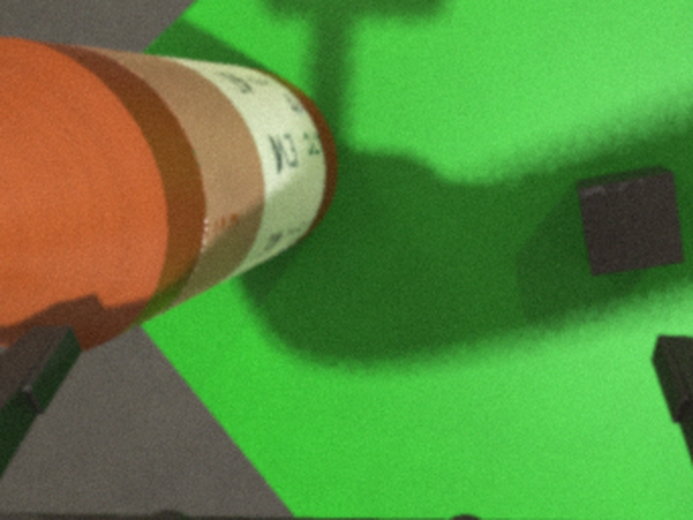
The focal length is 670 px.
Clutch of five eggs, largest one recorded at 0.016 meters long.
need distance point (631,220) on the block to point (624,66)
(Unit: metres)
0.056
